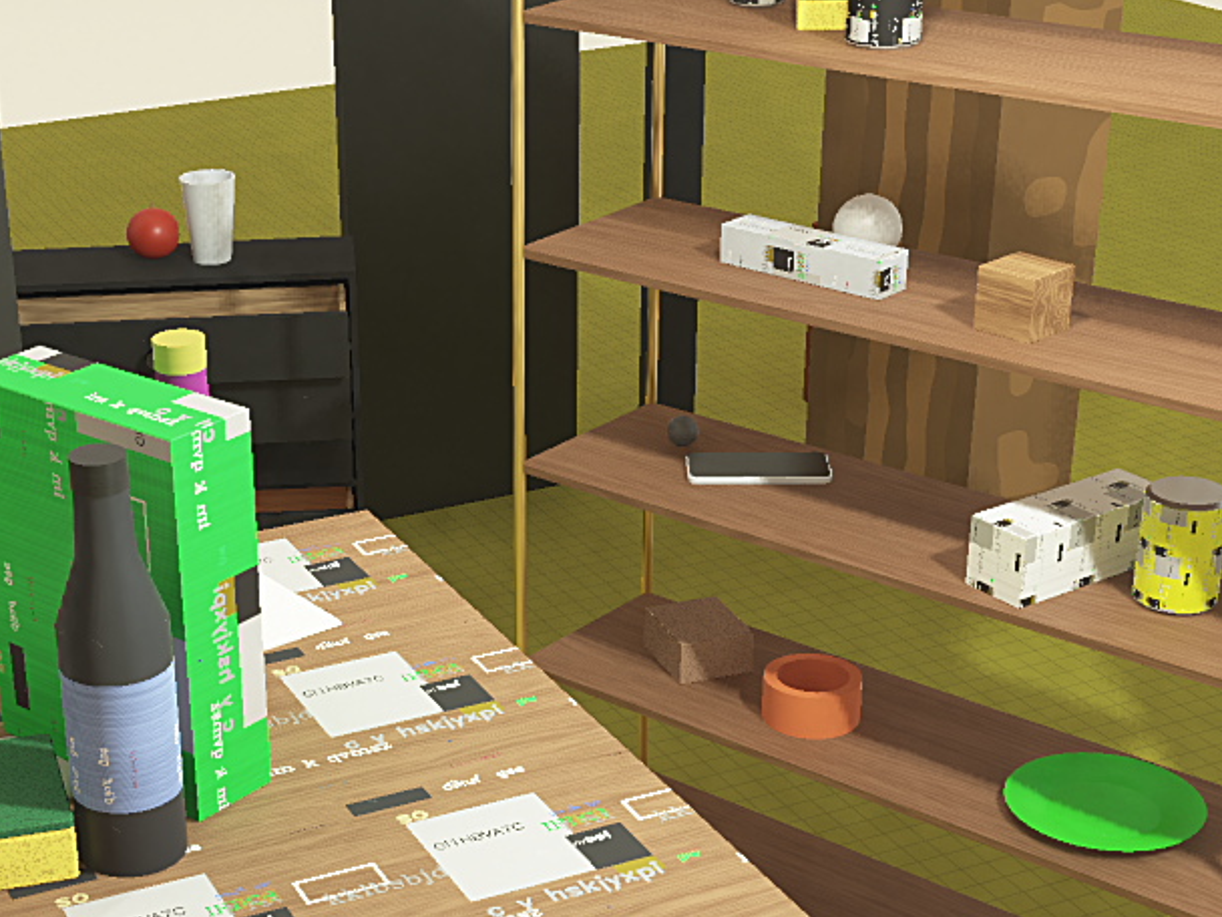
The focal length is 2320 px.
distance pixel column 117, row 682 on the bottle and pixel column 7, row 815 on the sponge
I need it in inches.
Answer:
Approx. 4.1 in.
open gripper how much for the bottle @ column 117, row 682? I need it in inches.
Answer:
Approx. 2.3 in.
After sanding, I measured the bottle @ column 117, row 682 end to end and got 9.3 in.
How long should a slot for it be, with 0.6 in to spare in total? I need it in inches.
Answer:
9.9 in.
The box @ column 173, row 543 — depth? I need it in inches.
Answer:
Approx. 47.8 in.
